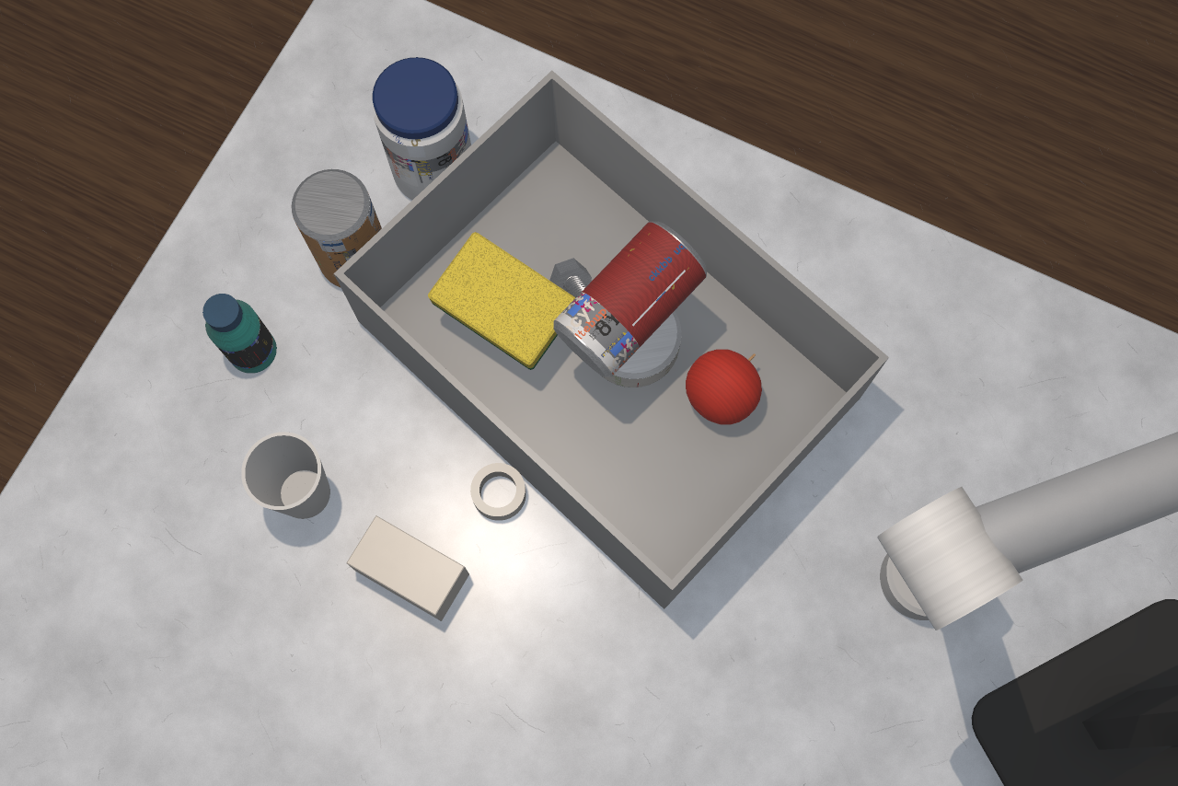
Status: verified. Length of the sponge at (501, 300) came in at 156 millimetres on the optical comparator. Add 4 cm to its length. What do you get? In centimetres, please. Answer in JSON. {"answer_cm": 19.6}
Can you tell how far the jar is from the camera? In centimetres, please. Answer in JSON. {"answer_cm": 153.2}
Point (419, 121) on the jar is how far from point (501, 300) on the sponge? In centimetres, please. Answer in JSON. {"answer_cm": 22.9}
